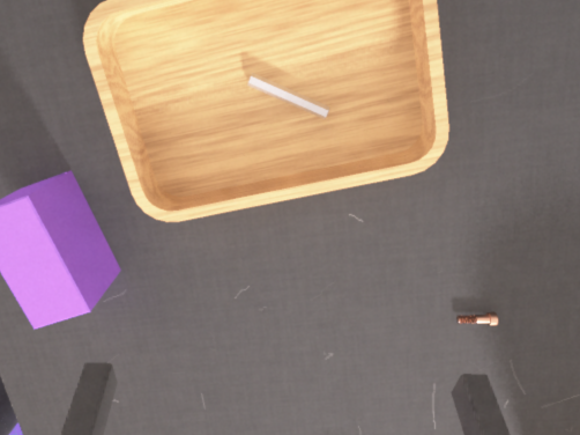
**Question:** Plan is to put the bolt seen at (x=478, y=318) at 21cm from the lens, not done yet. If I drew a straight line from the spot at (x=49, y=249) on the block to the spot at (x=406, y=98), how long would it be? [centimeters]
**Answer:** Approx. 19cm

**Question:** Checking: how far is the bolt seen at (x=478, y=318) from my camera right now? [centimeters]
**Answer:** Approx. 28cm

